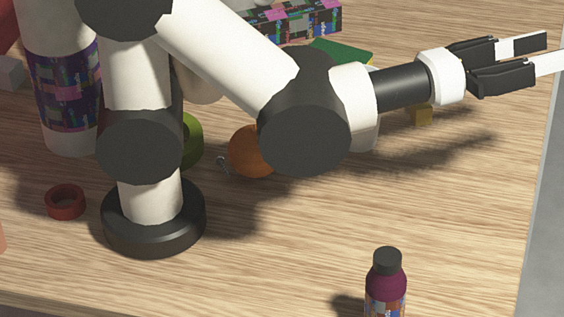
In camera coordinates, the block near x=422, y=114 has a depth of 145 cm.
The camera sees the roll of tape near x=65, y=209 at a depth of 132 cm.
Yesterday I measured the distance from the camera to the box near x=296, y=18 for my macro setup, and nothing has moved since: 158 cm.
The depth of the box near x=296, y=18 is 158 cm.
